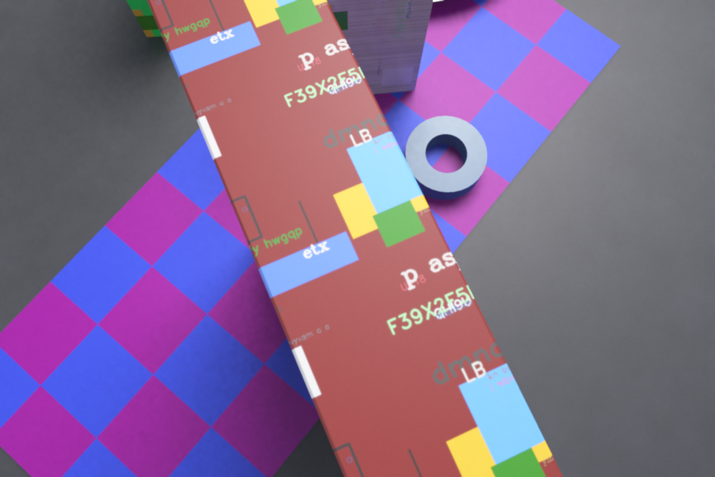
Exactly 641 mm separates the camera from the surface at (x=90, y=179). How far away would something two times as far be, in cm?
128.2 cm

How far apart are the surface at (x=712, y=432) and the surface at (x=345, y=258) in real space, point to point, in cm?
About 51.6 cm

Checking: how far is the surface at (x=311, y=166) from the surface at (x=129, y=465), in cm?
About 44.6 cm

